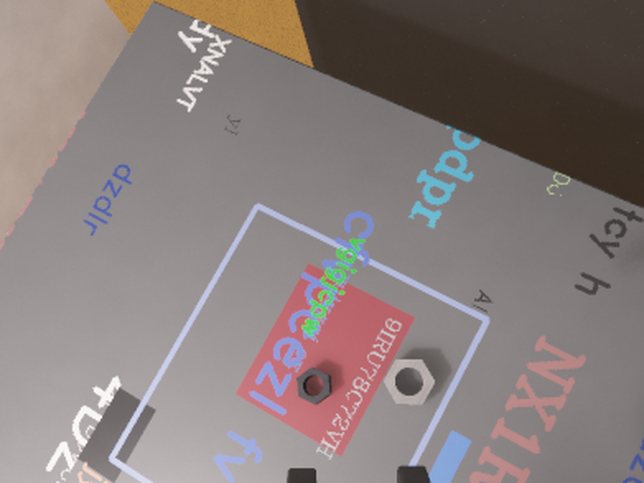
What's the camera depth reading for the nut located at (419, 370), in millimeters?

316 millimetres

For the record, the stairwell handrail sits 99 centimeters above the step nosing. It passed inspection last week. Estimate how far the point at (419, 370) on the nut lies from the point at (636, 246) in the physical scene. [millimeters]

149 millimetres

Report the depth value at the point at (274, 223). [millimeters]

371 millimetres

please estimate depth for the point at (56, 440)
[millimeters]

351 millimetres

